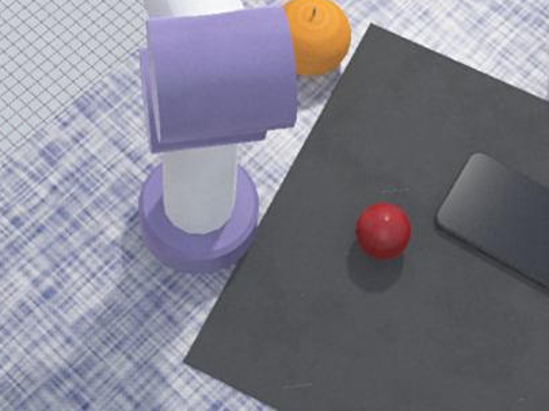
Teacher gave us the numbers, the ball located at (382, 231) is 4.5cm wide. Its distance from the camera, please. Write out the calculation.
Real size ≈ 4.5 cm (as stated)
Endpoints: (355, 231), (410, 231)
Apparent size = 410 − 355 = 55 px
Focal length ≈ 1400 px
Depth = focal length × real size ÷ apparent size = 1400 × 4.5 ÷ 55 = 114.5 cm
